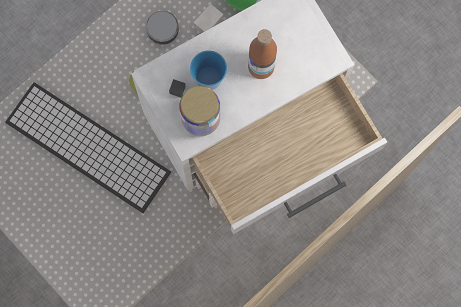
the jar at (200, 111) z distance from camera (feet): 7.9
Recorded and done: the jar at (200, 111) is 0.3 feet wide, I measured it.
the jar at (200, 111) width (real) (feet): 0.3
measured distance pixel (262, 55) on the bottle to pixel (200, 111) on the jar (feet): 0.6
